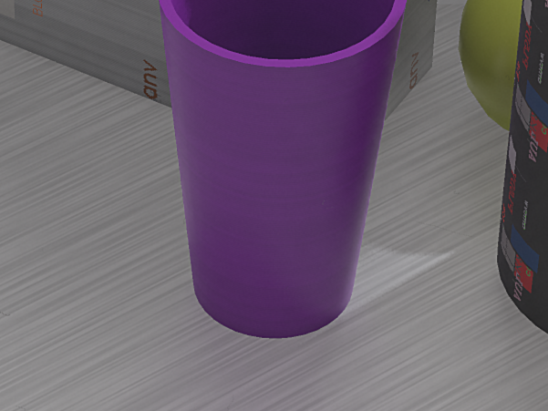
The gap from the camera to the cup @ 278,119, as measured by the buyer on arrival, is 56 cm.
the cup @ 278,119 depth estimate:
56 cm
